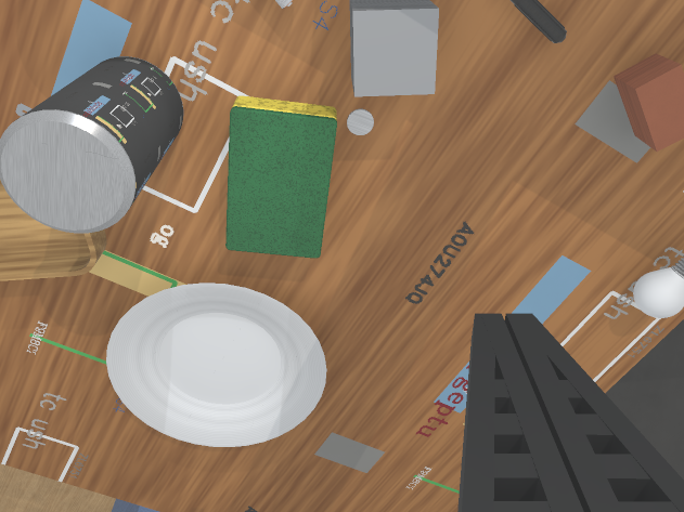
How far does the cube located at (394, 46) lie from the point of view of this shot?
0.324m
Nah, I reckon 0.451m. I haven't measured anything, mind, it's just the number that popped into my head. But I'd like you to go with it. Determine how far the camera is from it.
0.324m
